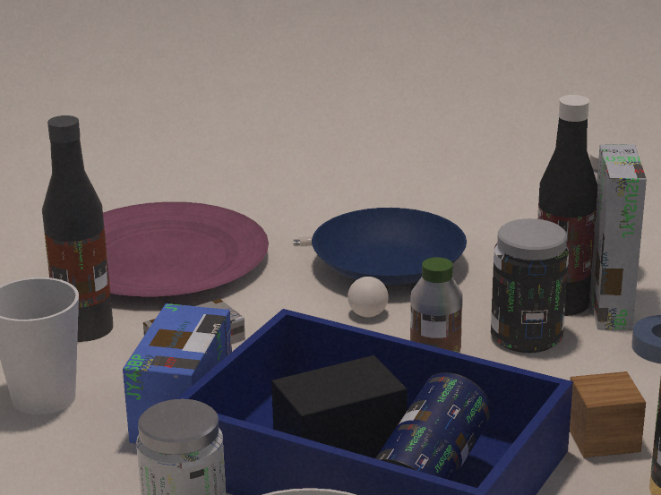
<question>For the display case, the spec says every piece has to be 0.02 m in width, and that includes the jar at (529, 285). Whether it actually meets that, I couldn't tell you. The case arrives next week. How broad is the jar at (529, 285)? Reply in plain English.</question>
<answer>The physical width of the jar at (529, 285) comes out to 0.07 m.</answer>
